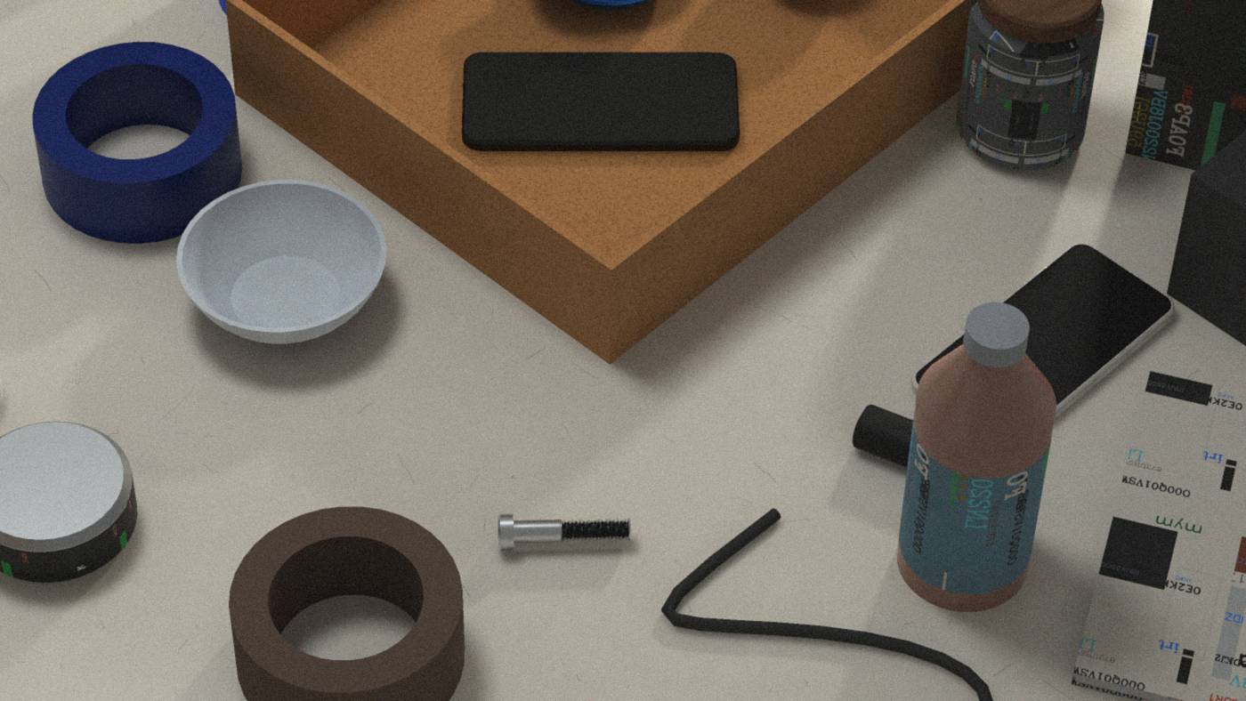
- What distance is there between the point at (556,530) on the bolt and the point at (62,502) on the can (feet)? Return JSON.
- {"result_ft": 0.8}
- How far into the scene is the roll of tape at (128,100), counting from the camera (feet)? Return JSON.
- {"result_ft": 6.1}
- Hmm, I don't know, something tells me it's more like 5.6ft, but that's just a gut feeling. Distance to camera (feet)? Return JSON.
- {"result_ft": 6.1}
